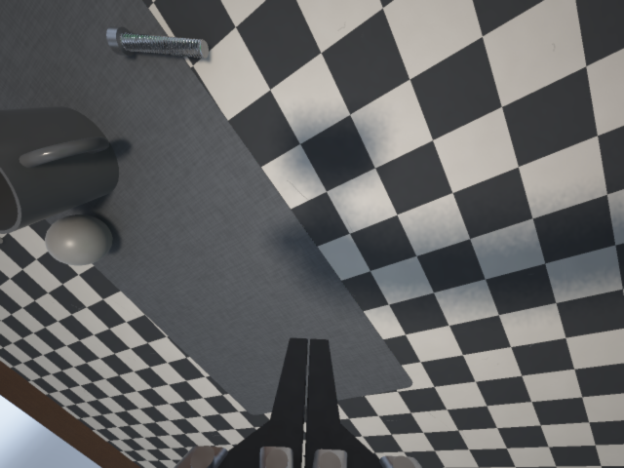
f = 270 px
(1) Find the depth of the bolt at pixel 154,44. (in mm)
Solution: ~202 millimetres
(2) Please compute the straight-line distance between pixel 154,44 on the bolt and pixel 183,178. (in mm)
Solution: ~110 millimetres
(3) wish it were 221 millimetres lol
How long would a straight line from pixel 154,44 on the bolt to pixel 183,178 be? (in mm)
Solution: ~110 millimetres
